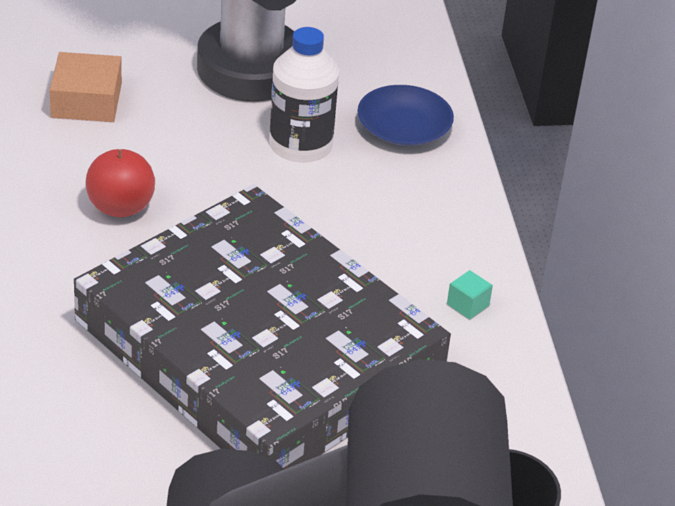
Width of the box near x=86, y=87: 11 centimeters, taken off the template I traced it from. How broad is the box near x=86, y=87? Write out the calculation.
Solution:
Real size ≈ 11.0 cm (given)
Answer: 11.0 cm
